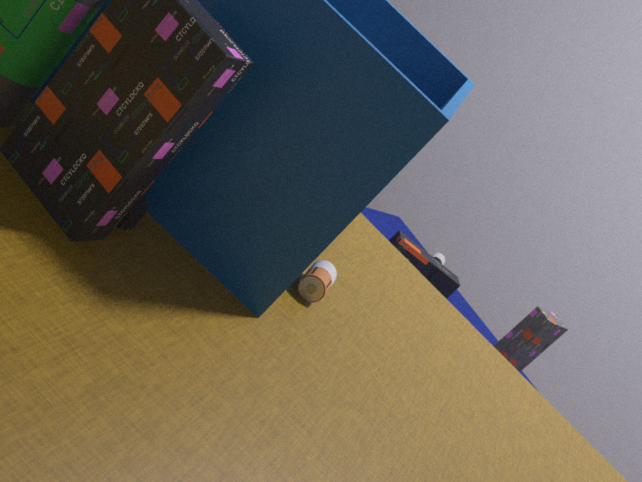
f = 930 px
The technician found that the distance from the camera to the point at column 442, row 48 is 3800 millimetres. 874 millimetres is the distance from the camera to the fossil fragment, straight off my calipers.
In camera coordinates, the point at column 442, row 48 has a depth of 3800 millimetres.
